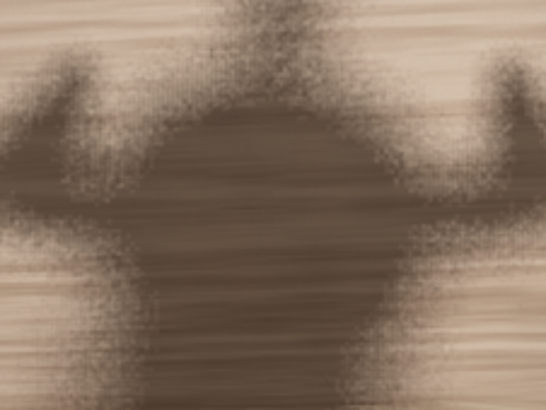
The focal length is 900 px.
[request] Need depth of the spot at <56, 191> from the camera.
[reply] 26.6 cm
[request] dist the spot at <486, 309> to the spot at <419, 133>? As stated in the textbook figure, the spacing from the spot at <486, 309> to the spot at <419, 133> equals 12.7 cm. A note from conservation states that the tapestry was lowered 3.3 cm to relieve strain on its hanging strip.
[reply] 12.7 cm
